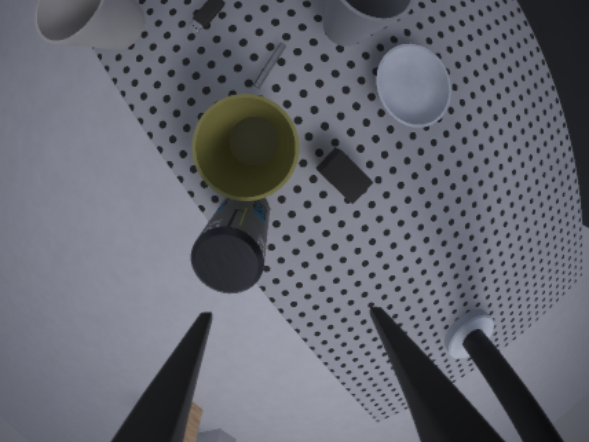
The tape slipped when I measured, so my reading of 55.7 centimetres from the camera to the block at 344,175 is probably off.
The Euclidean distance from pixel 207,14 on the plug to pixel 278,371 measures 135.3 centimetres.
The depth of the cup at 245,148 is 29.9 centimetres.
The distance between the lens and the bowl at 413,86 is 28.5 centimetres.
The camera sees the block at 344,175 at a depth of 28.6 centimetres.
